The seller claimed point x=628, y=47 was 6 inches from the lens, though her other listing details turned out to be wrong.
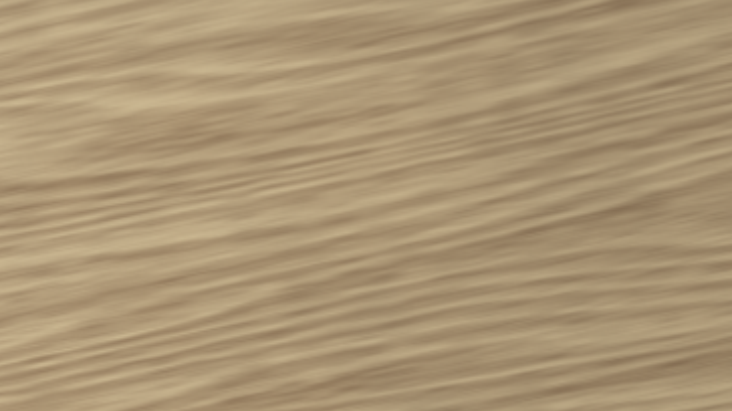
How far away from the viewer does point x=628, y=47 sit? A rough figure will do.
Estimated at 7 inches.
